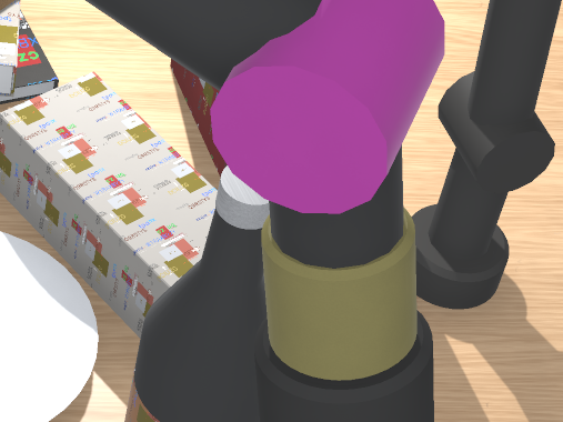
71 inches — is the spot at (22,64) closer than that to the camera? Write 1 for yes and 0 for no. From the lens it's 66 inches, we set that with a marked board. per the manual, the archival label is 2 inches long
1
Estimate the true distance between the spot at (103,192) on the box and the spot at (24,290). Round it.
Straight line: 4 inches.
